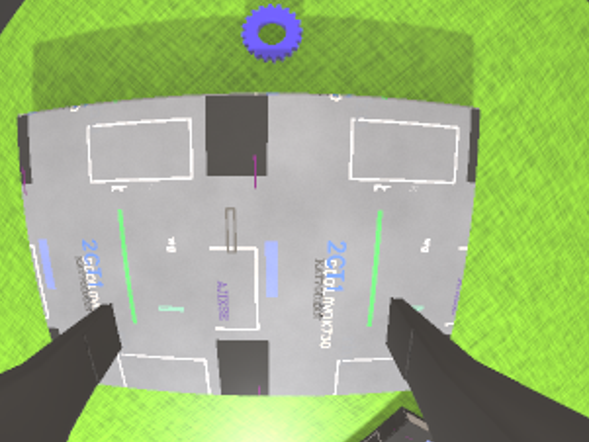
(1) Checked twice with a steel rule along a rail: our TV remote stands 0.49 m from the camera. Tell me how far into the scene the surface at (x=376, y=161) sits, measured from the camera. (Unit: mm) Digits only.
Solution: 173
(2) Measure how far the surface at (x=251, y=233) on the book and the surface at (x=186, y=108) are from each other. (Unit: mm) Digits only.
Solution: 67
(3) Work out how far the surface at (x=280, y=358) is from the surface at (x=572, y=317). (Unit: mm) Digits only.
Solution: 223
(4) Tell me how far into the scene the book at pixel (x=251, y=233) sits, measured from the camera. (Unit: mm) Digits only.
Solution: 179
